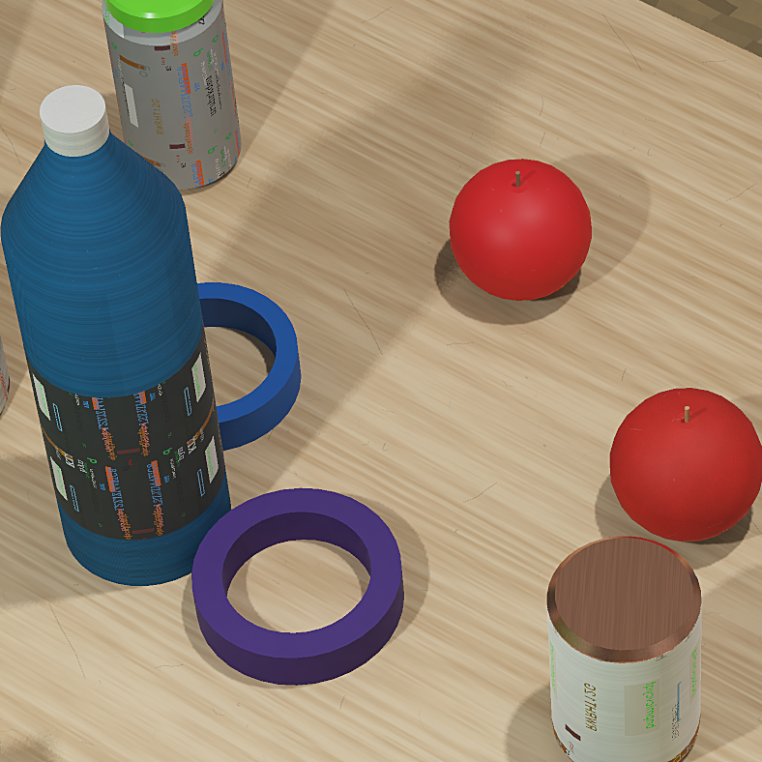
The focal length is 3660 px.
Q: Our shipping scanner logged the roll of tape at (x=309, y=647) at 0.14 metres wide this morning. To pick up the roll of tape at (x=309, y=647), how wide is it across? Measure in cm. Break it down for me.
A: Actual size = 14.0 cm (your figure)
So the width is 14.0 cm.
